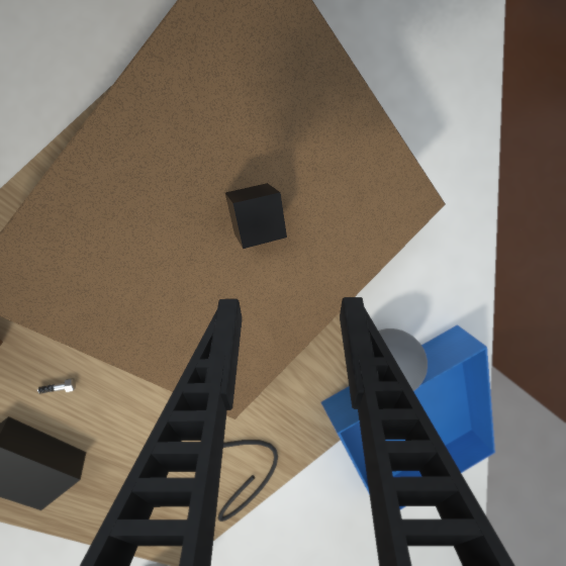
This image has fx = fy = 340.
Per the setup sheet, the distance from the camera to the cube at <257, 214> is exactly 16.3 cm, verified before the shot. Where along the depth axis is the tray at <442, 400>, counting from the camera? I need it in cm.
43.3 cm
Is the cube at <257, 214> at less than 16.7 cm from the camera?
Yep
